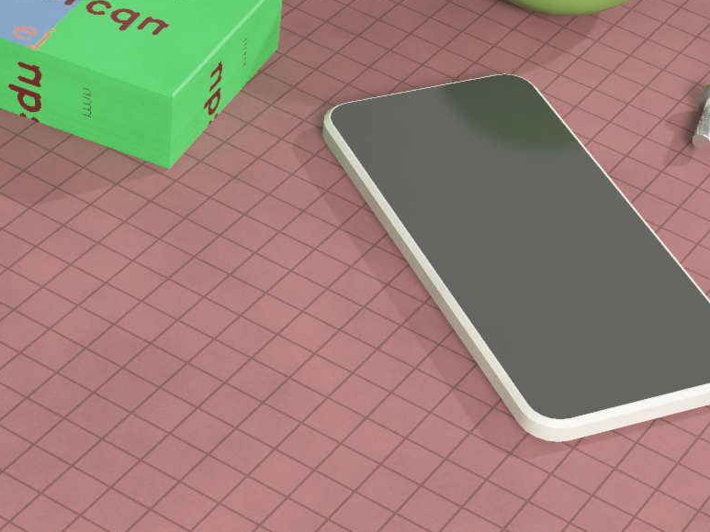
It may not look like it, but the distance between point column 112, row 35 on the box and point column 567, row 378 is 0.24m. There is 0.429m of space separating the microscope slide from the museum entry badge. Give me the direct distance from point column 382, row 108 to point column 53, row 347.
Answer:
Around 0.192m.
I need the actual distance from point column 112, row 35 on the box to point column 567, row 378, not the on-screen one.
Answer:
0.24m.
